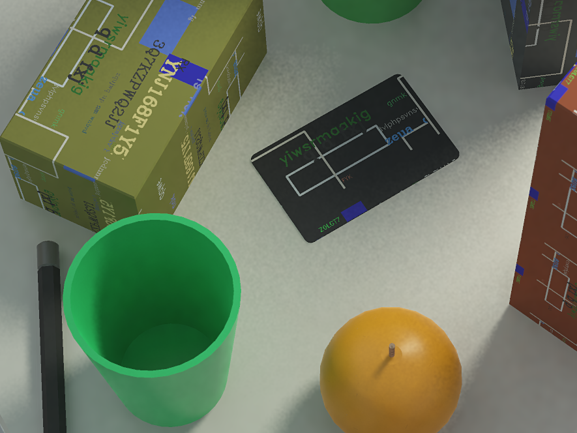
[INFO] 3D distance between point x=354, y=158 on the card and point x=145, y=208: 112 millimeters
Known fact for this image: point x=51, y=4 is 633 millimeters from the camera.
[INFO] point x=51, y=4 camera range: 633 millimeters
